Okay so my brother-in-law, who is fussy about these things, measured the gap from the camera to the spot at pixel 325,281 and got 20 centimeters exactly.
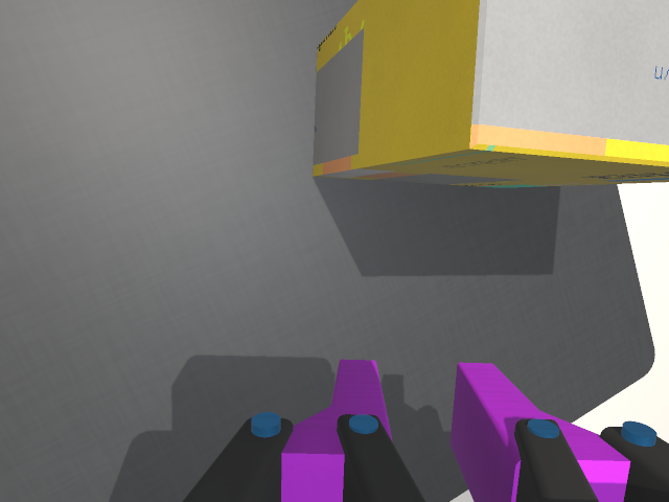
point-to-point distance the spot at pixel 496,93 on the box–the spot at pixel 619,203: 20 centimeters
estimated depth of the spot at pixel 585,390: 25 centimeters
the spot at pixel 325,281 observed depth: 20 centimeters
